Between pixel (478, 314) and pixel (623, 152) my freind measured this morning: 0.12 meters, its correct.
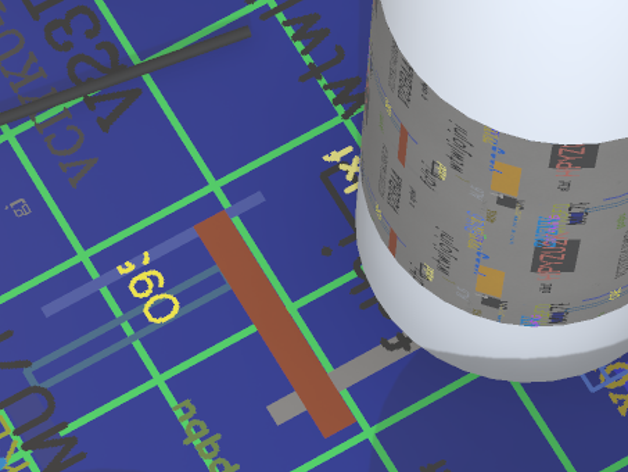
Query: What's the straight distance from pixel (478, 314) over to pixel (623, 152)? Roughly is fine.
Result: Measured point to point, pixel (478, 314) and pixel (623, 152) are 0.12 meters apart.
